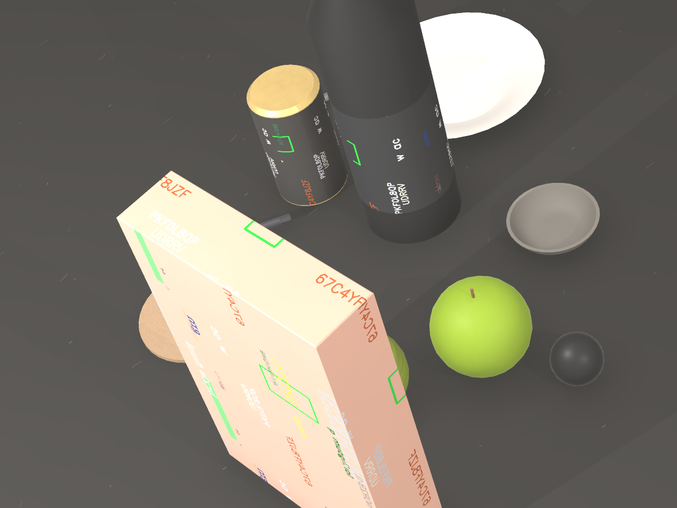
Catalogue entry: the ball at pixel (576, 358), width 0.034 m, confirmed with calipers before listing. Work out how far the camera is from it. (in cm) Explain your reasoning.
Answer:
Actual size = 3.4 cm (given)
Endpoints: (549, 358), (603, 358)
Apparent size = 603 - 549 = 54 px
Focal length ≈ 1590 px
Distance = focal length * actual size / apparent size = 1590 * 3.4 / 54 = 100.1 cm
